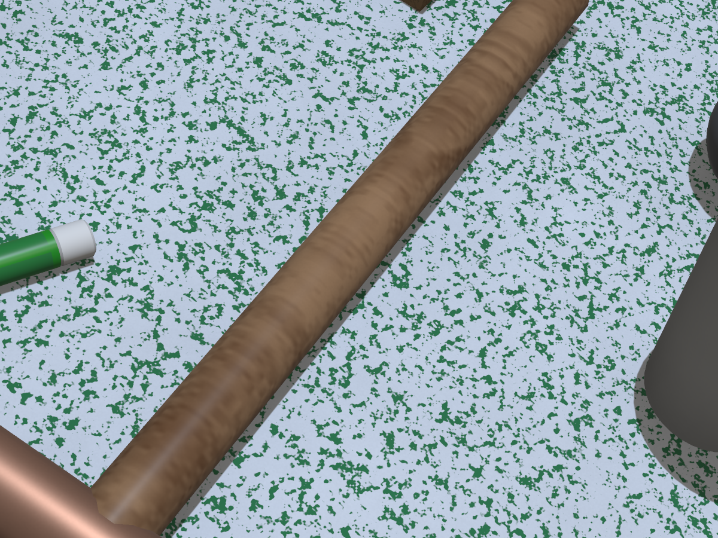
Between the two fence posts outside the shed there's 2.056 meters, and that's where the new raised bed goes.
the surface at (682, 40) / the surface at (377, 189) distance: 0.18 meters
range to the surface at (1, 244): 0.465 meters
